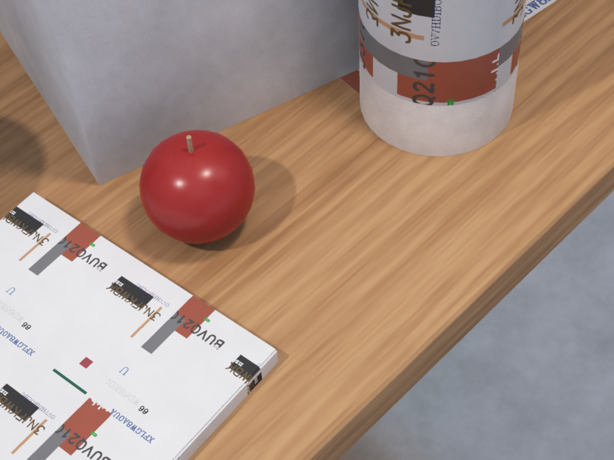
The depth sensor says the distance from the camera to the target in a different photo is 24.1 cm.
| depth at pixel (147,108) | 64.4 cm. |
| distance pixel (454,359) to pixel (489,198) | 77.4 cm. |
